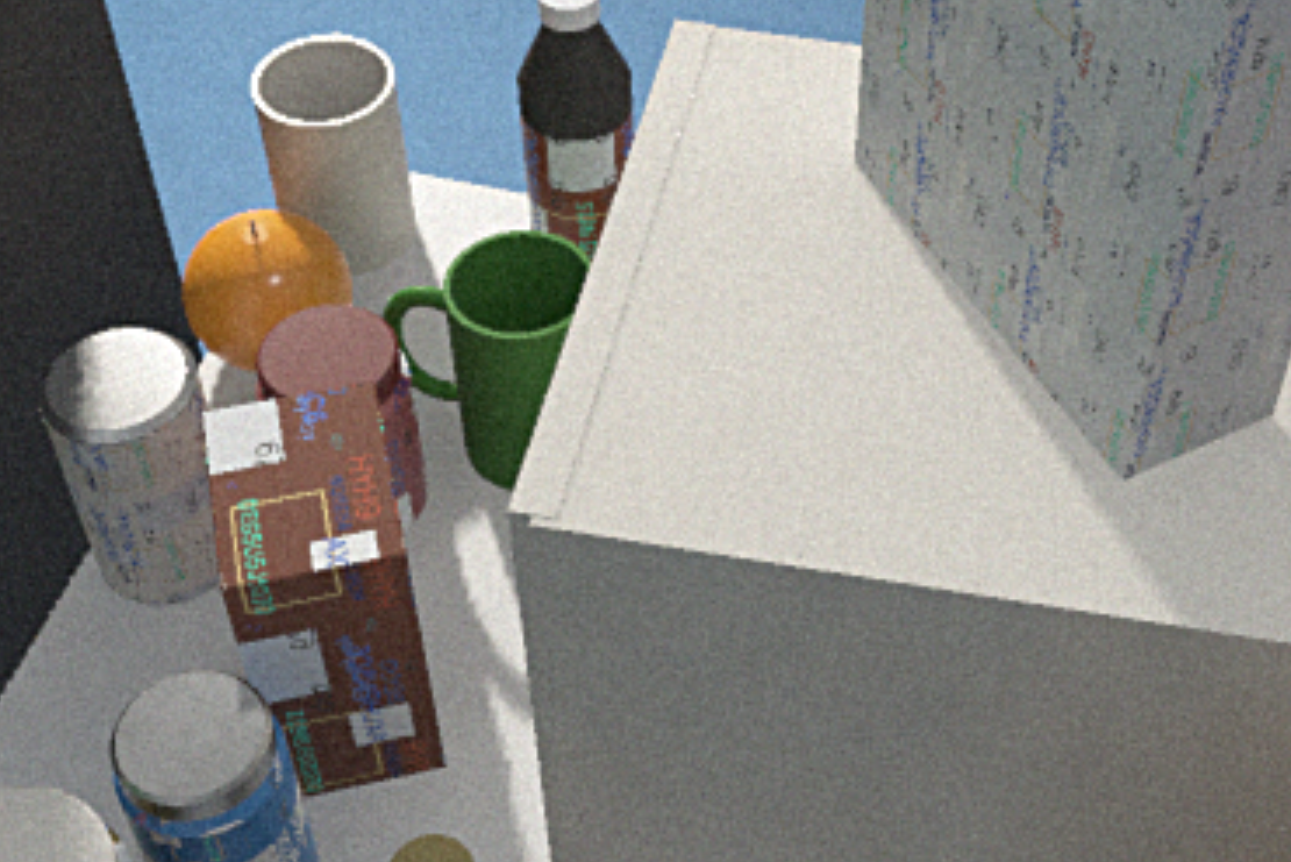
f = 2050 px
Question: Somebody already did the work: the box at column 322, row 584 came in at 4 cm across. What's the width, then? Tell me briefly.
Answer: 4 cm

